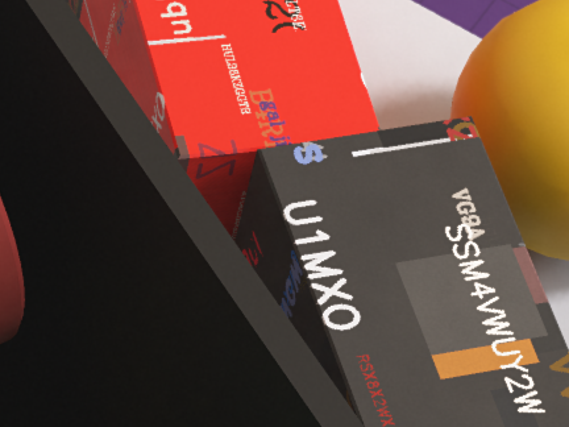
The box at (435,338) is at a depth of 112.3 centimetres.
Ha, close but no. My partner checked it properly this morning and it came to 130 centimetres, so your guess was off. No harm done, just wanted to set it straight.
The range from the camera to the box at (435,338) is 130 centimetres.
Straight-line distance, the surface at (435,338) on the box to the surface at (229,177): 10 centimetres.
